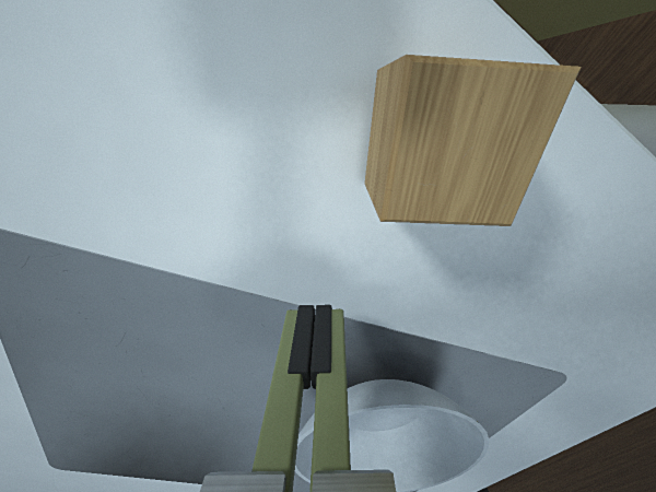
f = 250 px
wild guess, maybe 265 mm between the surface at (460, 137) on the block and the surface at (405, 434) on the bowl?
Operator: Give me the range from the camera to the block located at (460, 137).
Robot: 65 mm
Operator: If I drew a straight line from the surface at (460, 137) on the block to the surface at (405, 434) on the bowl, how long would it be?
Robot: 242 mm
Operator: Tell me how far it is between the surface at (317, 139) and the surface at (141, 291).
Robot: 127 mm
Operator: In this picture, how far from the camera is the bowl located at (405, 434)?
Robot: 215 mm
